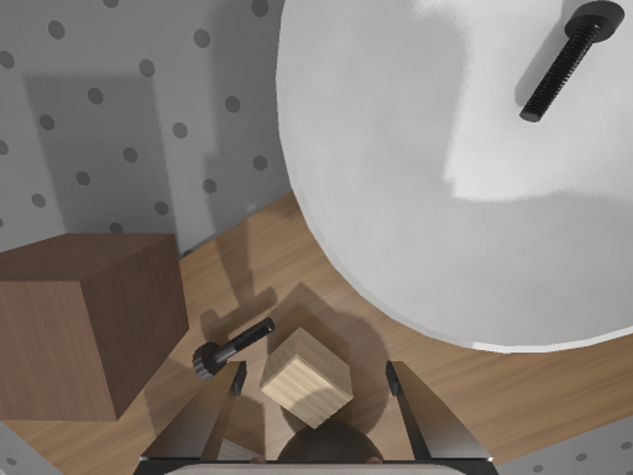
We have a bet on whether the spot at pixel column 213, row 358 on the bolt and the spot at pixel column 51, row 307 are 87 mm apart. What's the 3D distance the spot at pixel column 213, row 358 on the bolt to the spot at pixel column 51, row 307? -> Approximately 76 mm
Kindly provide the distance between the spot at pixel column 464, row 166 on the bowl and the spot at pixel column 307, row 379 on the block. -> Approximately 124 mm
